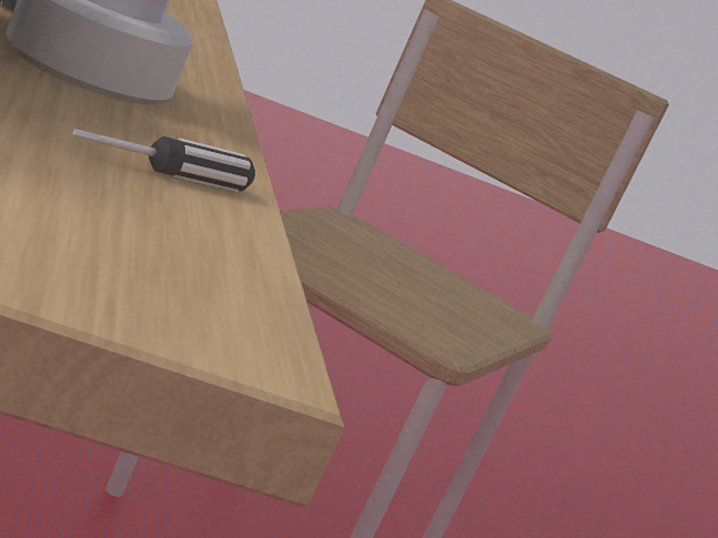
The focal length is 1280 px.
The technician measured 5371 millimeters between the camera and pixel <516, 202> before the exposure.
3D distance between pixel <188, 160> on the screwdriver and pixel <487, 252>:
3898 millimeters
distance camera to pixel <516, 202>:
5371 millimeters
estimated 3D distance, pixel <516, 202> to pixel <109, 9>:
4866 millimeters
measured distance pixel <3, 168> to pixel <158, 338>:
113 millimeters
